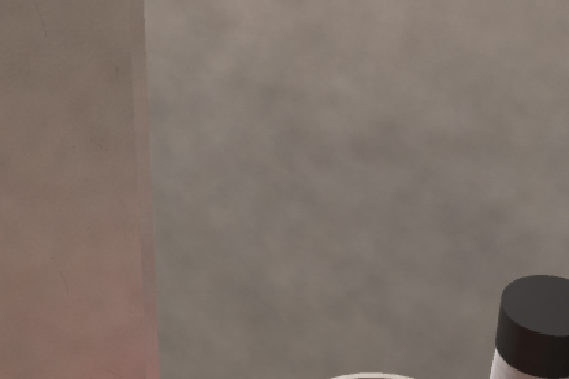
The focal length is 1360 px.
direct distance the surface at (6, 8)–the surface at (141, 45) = 5.2 centimetres
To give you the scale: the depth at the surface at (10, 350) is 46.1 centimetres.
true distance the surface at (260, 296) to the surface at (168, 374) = 13.7 centimetres
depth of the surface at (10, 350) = 46.1 centimetres
